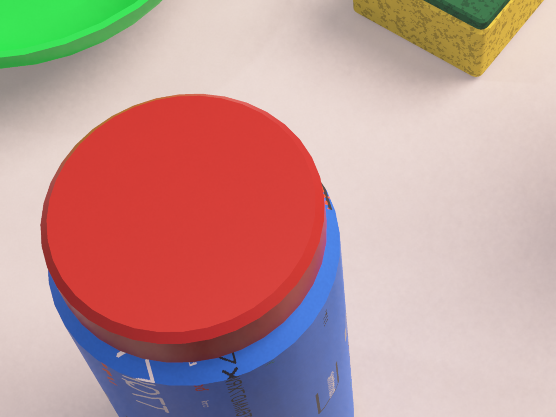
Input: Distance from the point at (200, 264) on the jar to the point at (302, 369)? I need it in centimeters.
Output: 4.6
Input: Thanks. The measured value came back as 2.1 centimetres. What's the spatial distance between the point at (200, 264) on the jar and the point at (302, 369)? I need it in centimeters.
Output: 2.1
